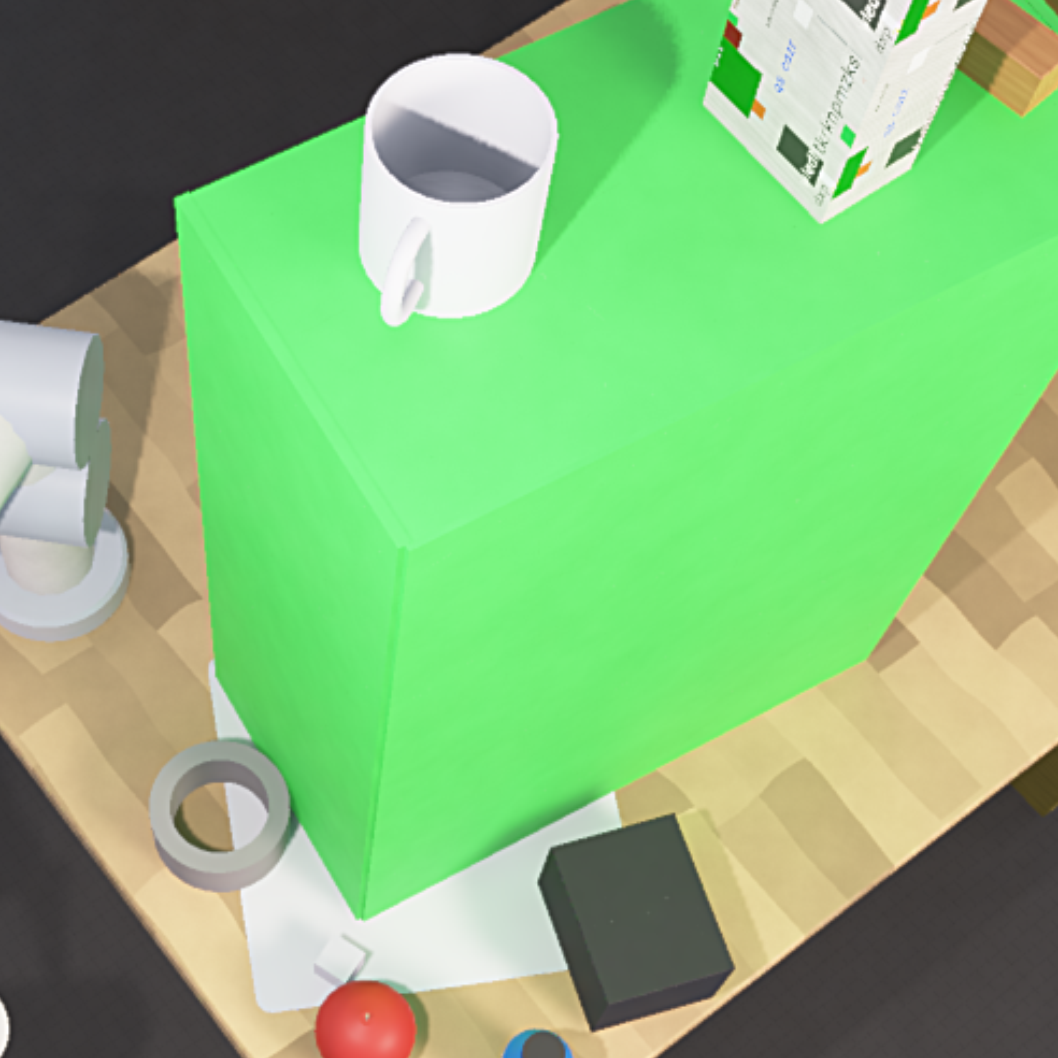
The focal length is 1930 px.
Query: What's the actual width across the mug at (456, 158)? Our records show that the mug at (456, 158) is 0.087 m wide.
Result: 0.087 m
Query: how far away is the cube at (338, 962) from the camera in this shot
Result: 1.45 m
